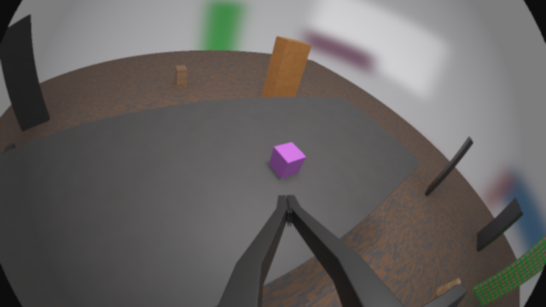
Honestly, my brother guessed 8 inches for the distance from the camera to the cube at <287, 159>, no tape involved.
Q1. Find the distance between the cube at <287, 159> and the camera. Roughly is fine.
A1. 15 inches

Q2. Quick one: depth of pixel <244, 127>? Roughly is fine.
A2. 21 inches

